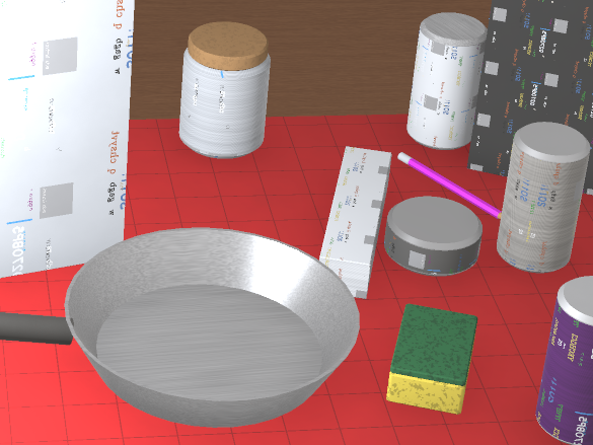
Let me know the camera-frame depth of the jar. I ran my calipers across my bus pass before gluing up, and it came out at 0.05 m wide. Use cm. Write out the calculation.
True span ≈ 8.1 cm
Edges: (181, 87), (266, 93)
Apparent span = √((266 - 181)² + (93 - 87)²) = 85 px
Focal length ≈ 1930 px
Distance = focal length · true span / apparent span = 1930 · 8.1 / 85 = 183.9 cm
